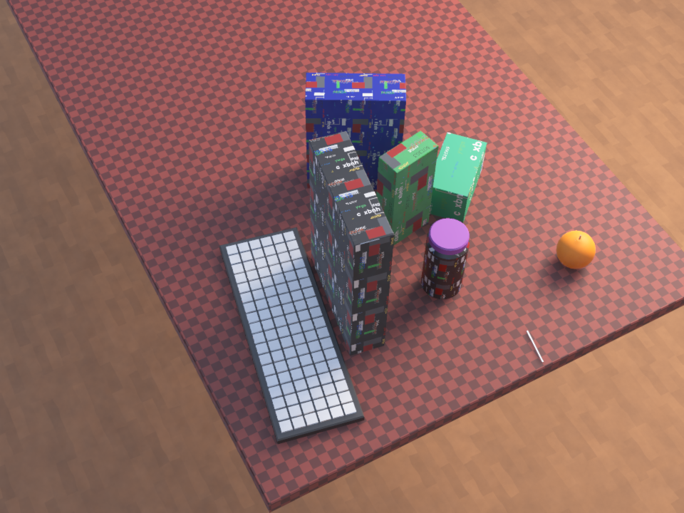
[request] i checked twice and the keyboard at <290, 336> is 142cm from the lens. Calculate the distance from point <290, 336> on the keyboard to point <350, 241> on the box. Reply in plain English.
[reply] The direct distance between point <290, 336> on the keyboard and point <350, 241> on the box works out to 25cm.
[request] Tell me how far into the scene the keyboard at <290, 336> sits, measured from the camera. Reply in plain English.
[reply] The keyboard at <290, 336> sits 142cm from the camera.
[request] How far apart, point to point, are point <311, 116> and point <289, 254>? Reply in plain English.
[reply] The direct distance between point <311, 116> and point <289, 254> works out to 21cm.
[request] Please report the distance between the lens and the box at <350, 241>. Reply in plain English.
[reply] The range from the camera to the box at <350, 241> is 122cm.
